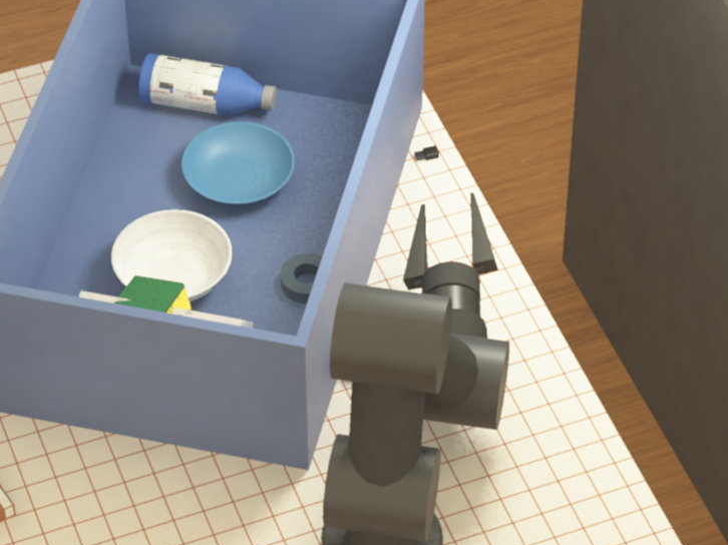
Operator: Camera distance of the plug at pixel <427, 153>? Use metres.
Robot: about 3.39 m
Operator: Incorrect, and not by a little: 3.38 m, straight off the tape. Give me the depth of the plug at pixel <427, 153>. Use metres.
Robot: 3.38 m
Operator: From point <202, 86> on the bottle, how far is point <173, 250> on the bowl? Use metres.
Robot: about 0.24 m
